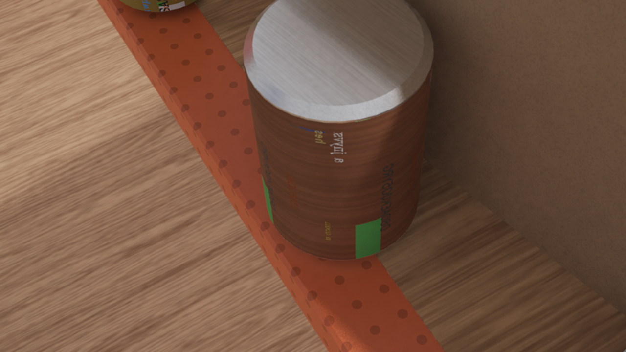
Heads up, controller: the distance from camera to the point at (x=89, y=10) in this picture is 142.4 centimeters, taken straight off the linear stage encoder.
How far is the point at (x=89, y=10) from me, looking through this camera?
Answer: 142.4 centimeters
